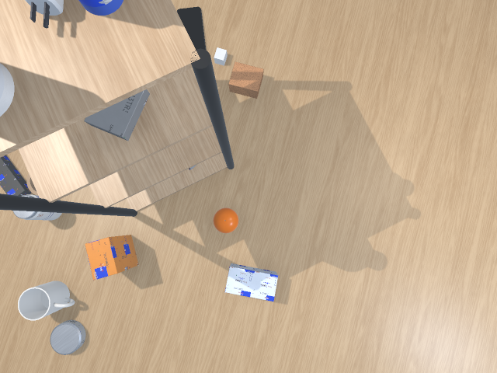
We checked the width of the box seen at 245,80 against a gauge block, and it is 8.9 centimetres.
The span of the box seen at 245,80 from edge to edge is 8.9 centimetres.
